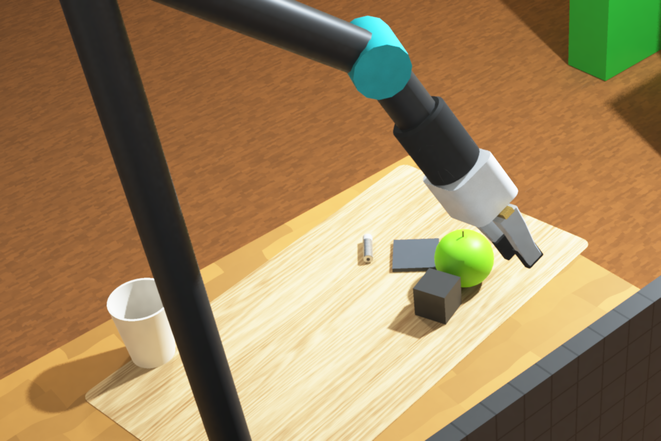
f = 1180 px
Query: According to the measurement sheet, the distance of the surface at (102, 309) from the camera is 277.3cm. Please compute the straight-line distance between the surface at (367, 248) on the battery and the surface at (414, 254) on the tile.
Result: 6.7cm
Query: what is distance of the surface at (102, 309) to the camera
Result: 277.3cm
